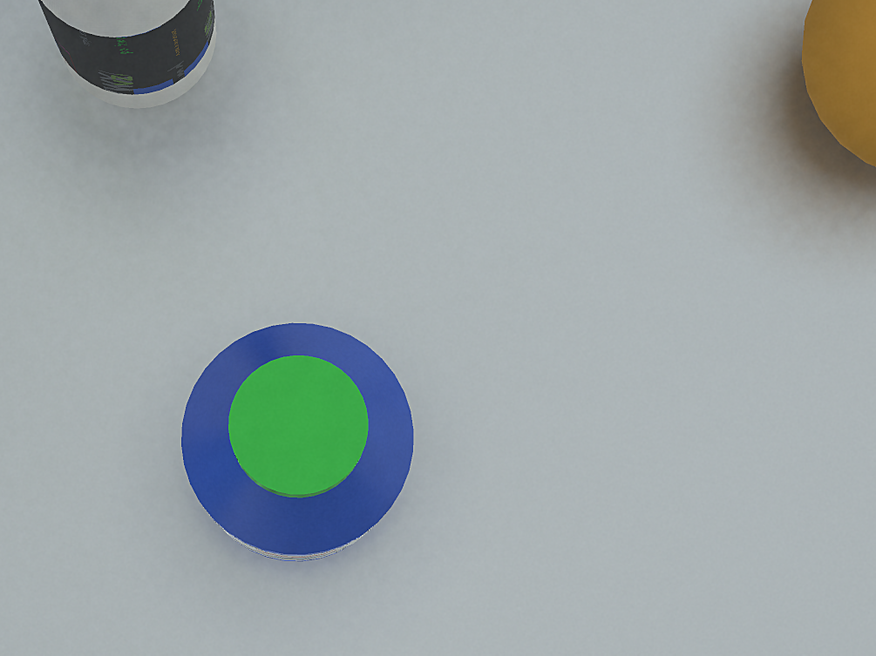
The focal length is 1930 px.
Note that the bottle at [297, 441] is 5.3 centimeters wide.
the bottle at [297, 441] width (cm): 5.3
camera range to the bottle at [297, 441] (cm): 41.3
